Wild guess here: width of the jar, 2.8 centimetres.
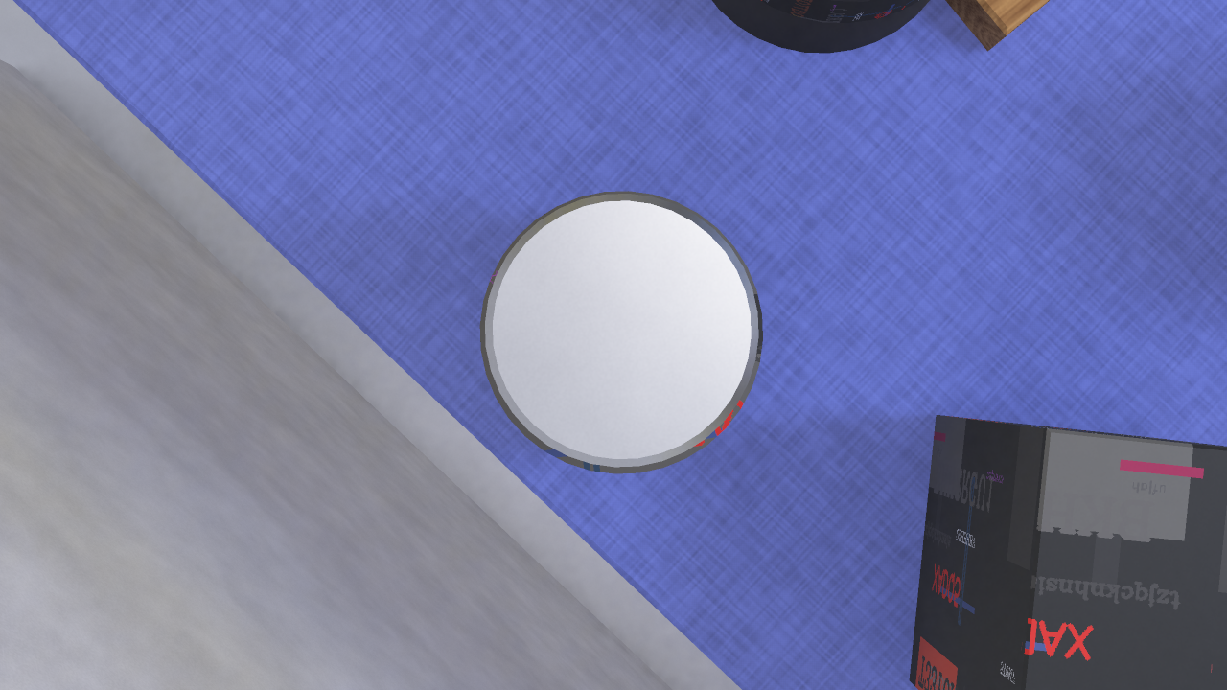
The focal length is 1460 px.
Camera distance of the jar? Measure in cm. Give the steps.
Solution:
Actual span ≈ 6.8 cm
Endpoints: (495, 269), (747, 395)
Span in pixels = √((747 − 495)² + (395 − 269)²) = 282 px
Depth = focal length × actual span / span in pixels = 1460 × 6.8 / 282 = 35.2 cm
